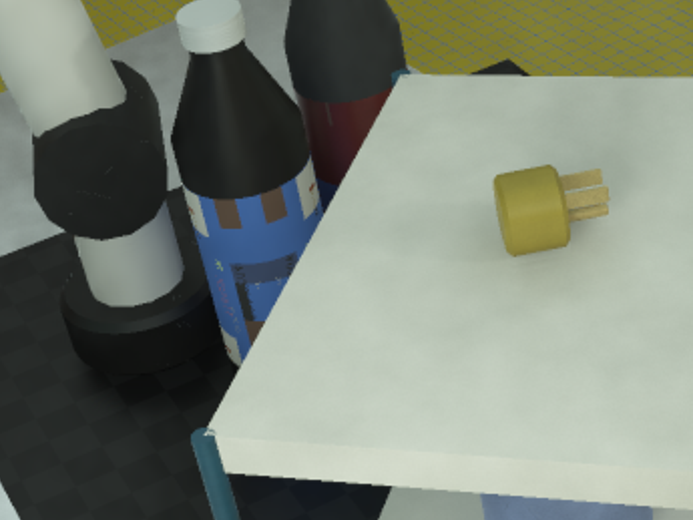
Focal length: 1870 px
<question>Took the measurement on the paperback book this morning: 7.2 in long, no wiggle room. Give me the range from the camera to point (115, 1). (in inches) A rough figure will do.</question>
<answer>118 in from the camera.</answer>
